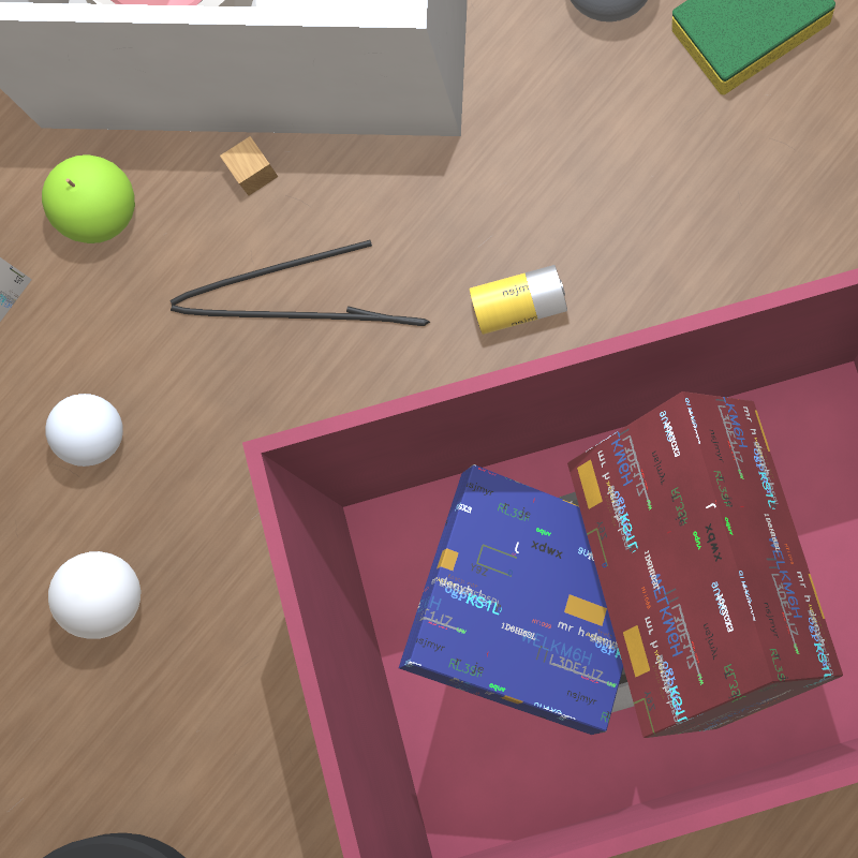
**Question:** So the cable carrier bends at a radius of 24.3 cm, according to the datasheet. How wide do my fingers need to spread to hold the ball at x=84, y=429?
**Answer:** Somewhere near 4.7 cm.

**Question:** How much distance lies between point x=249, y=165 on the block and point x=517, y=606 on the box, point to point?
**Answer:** The distance is about 38.6 cm.

